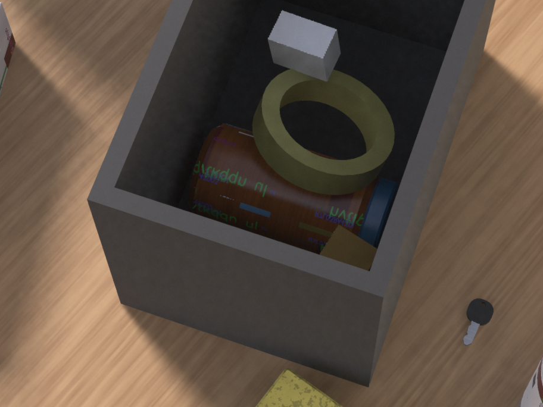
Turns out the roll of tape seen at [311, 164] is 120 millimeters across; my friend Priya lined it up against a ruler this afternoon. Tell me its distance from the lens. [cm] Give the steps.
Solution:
True size = 12.0 cm (from the question)
Edges: (262, 96), (382, 164)
Size in the image = √((382 - 262)² + (164 - 96)²) = 138 px
Focal length ≈ 1630 px
Distance from the camera = focal length · true size / size in the image = 1630 · 12.0 / 138 = 141.7 cm
